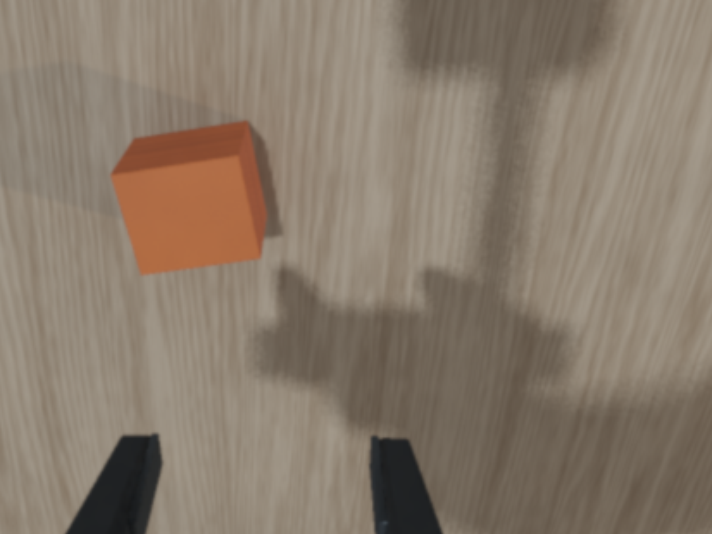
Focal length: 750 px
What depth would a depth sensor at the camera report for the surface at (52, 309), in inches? 11.9 in
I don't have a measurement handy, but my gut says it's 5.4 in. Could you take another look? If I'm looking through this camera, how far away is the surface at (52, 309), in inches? 11.9 in
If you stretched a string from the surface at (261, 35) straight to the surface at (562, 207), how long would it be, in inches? 5.1 in
